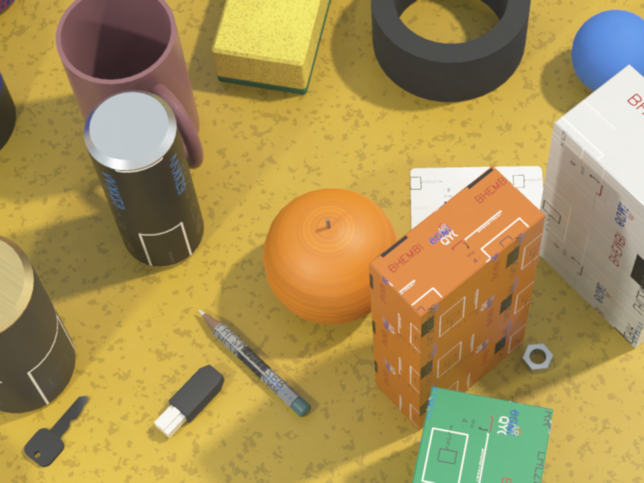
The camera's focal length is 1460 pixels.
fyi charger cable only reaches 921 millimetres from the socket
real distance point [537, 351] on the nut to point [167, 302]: 235 millimetres
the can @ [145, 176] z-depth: 833 millimetres
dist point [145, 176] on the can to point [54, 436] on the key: 176 millimetres
